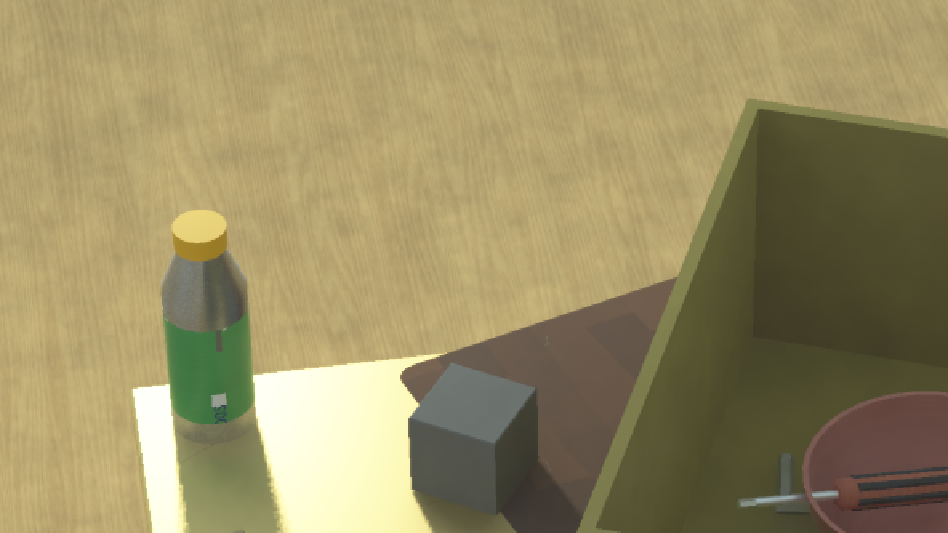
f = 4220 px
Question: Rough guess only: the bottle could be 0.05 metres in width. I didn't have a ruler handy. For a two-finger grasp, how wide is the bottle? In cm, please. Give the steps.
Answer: Depth ~ 235.7 cm
Edge pixels: (164, 330), (248, 323)
Apparent span = sqrt((248 - 164)**2 + (330 - 323)**2) = 84 px
Physical span = depth * apparent span / focal length = 235.7 * 84 / 4220 = 4.7 cm
